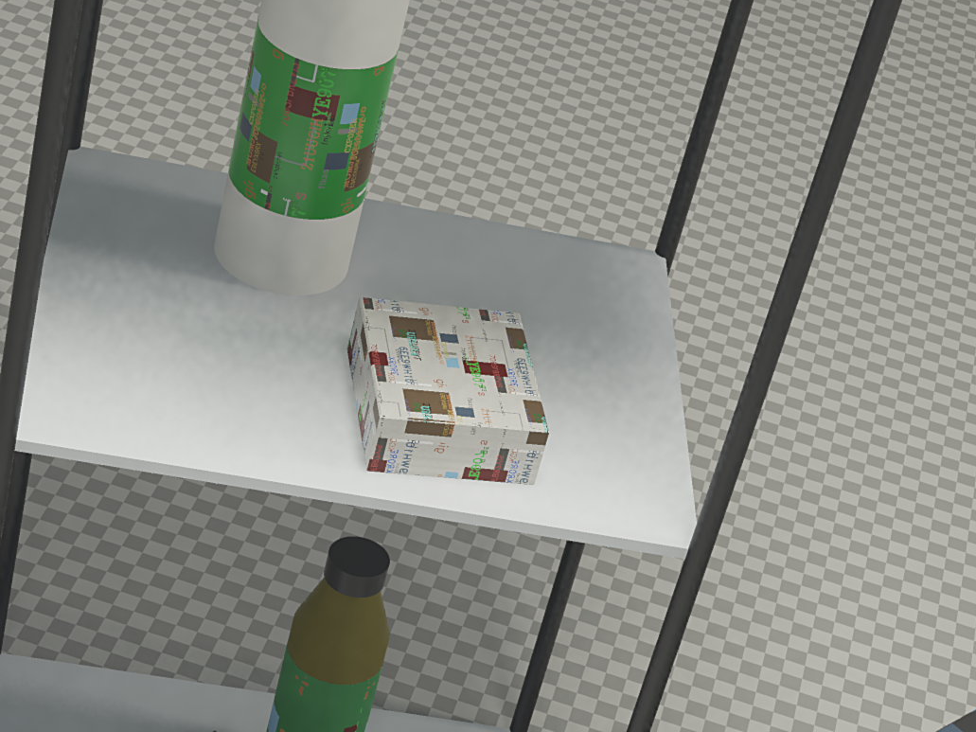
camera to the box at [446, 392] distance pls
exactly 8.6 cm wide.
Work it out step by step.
Real size = 8.6 cm (from the question)
Edge pixels: (352, 383), (540, 398)
Apparent size = sqrt((540 - 352)**2 + (398 - 383)**2) = 189 px
Focal length ~ 2690 px
Depth = focal length * real size / apparent size = 2690 * 8.6 / 189 = 122.4 cm
